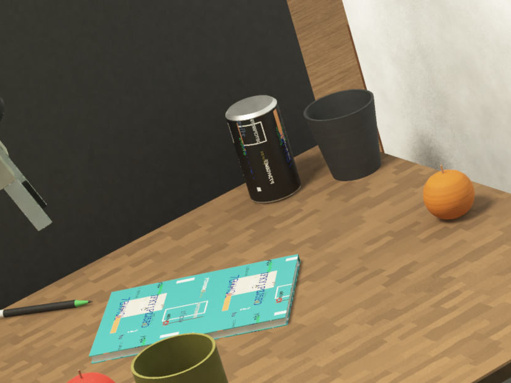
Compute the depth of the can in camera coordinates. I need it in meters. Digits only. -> 2.8
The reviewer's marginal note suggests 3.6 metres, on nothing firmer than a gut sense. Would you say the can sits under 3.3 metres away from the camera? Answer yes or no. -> yes
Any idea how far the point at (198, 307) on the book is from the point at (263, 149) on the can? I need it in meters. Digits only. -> 0.3
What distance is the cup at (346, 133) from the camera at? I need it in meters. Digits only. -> 2.8
